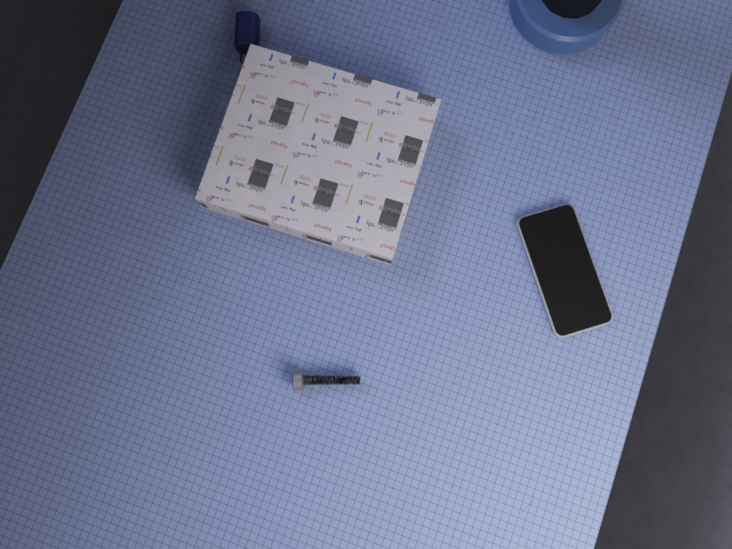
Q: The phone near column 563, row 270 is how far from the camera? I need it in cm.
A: 62.5 centimeters
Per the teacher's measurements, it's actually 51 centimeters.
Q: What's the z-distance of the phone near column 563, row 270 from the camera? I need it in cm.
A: 51 centimeters
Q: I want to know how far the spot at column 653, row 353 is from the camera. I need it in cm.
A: 96.6 centimeters
